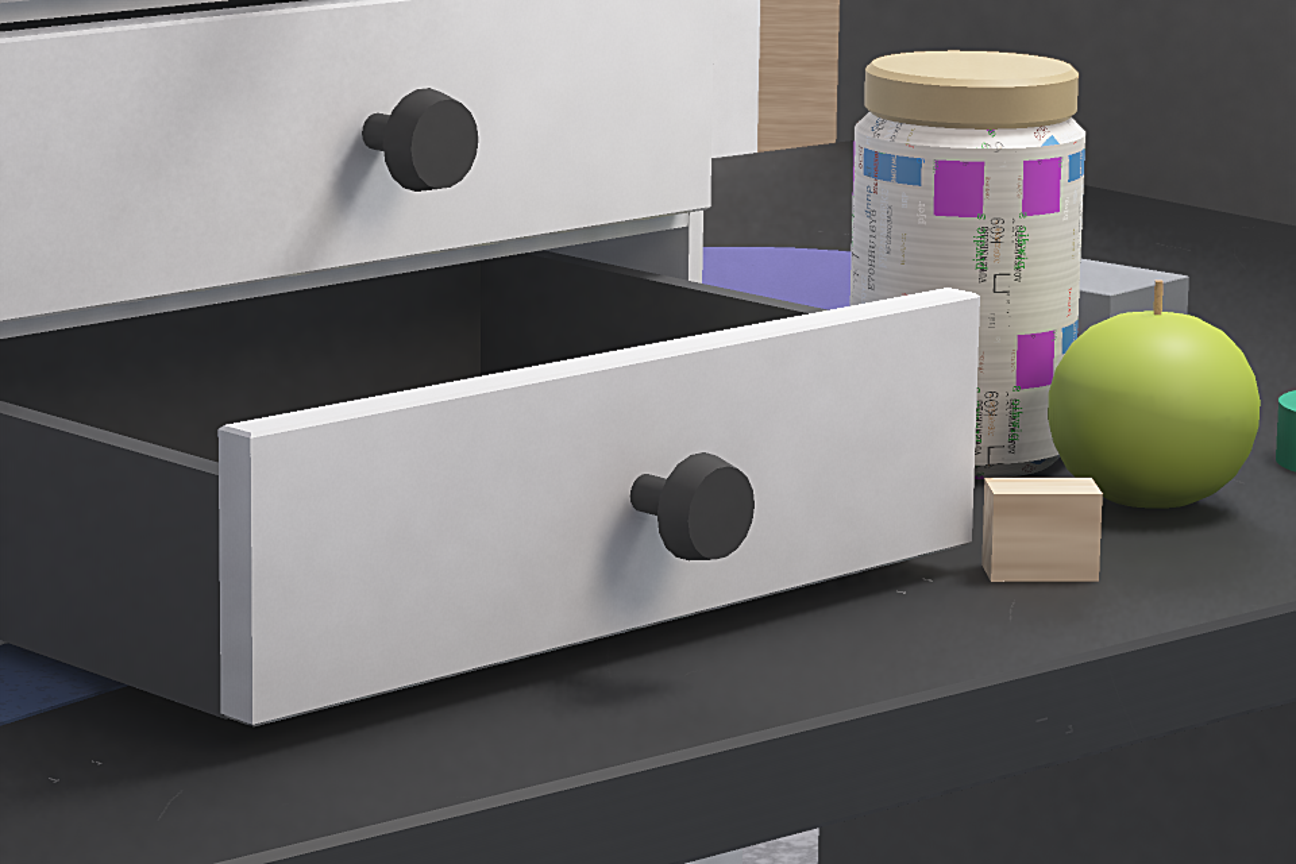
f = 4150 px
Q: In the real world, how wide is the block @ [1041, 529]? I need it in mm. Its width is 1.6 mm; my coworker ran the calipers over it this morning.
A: 1.6 mm can't be right. It looks like about 33 mm.
